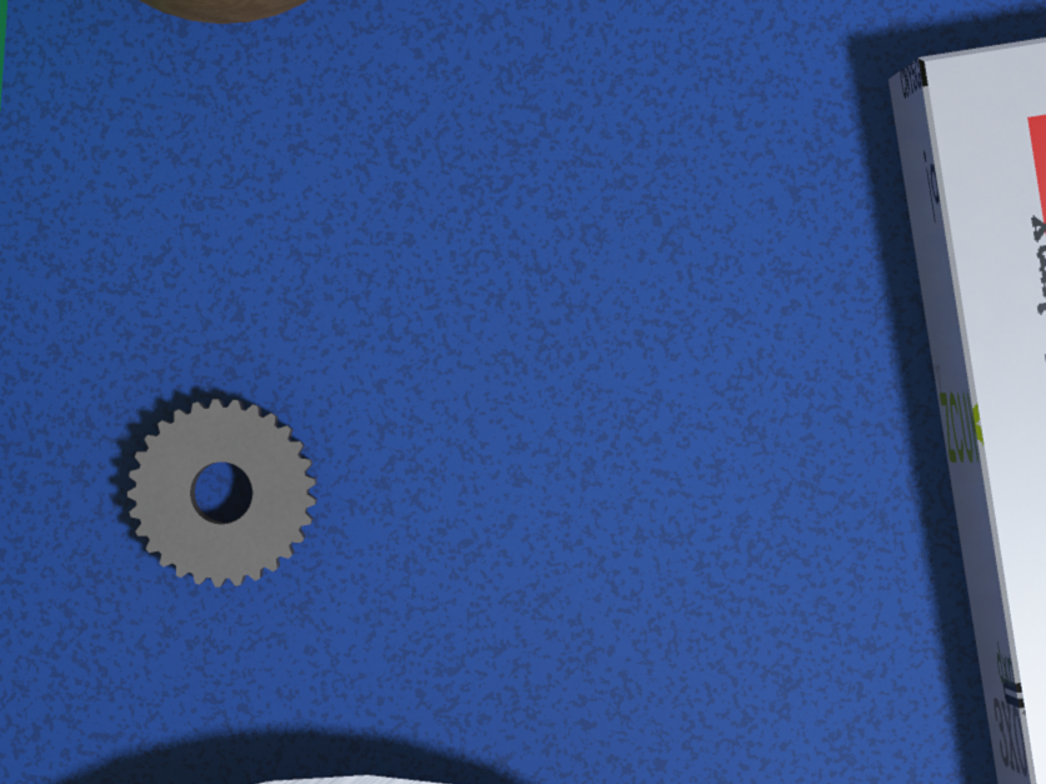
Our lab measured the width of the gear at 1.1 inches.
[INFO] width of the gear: 1.1 inches
